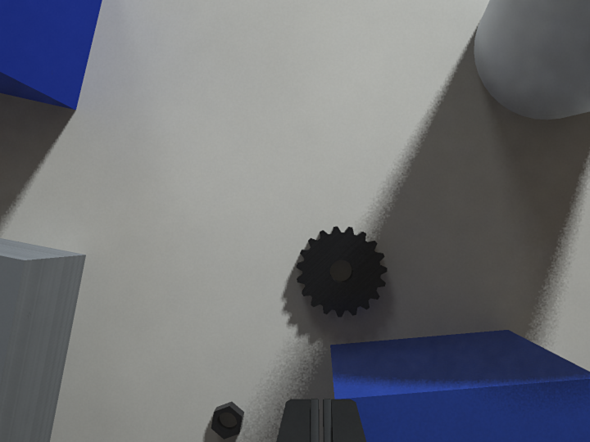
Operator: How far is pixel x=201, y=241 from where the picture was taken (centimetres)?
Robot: roughly 18.2 centimeters
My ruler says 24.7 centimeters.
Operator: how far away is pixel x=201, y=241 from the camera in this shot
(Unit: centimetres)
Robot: 24.7 centimeters
